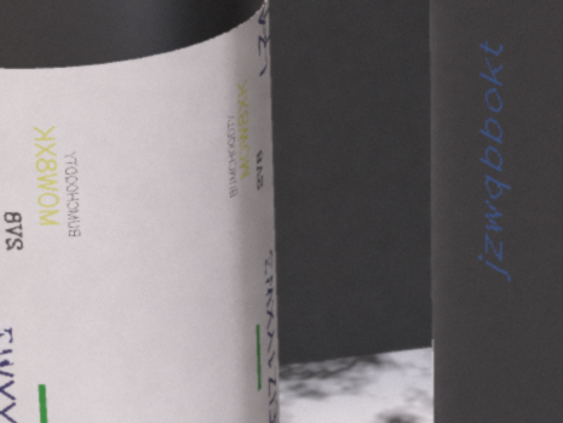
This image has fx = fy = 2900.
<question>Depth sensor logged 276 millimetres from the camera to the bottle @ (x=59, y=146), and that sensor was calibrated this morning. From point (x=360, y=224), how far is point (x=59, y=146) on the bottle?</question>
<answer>98 millimetres</answer>
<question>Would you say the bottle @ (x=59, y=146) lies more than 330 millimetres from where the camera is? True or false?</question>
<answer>false</answer>
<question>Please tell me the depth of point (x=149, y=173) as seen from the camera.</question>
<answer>280 millimetres</answer>
